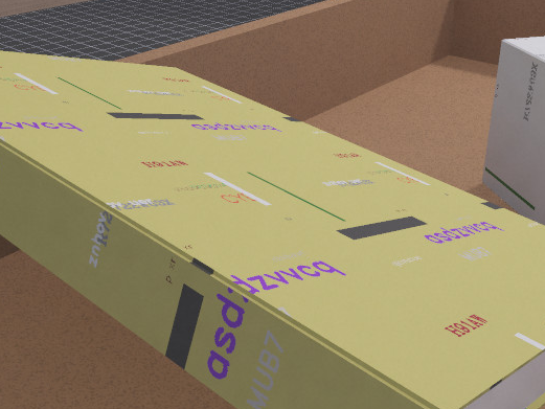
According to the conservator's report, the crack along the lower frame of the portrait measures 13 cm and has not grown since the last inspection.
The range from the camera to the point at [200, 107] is 30.3 cm.
